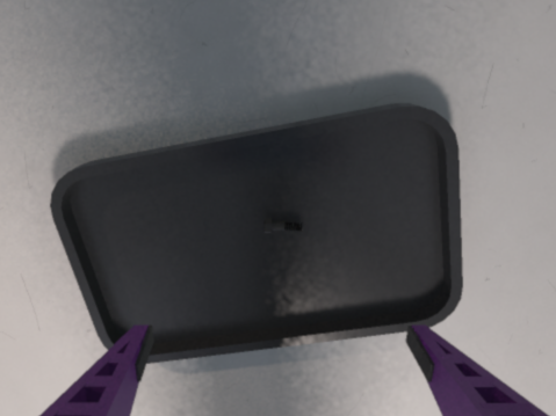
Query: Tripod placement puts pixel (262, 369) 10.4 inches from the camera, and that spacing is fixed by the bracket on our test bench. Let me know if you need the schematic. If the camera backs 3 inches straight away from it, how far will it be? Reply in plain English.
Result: Going by the figure you gave, it's 13.4 inches.
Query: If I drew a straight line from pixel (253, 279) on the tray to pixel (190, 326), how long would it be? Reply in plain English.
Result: Straight line: 2.1 inches.
